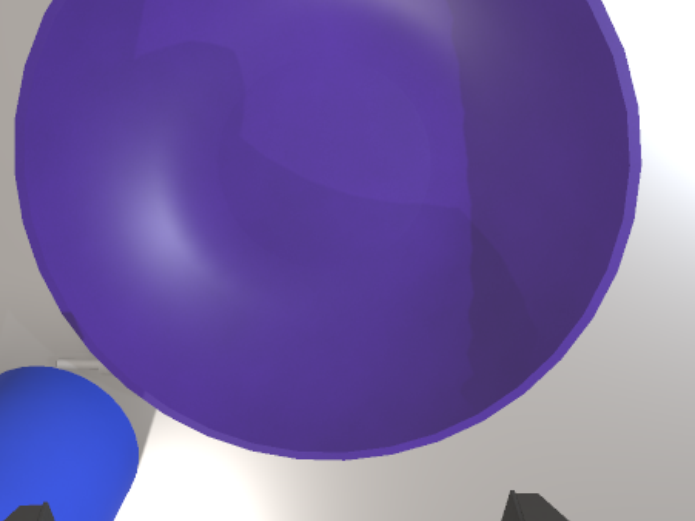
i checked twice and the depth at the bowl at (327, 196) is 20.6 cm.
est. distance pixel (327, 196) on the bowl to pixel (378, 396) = 6.2 cm
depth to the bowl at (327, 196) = 20.6 cm
